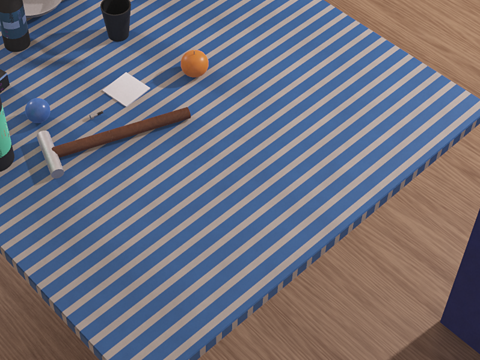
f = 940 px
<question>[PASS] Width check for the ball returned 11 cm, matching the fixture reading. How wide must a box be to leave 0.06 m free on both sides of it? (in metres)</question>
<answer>0.23 m</answer>
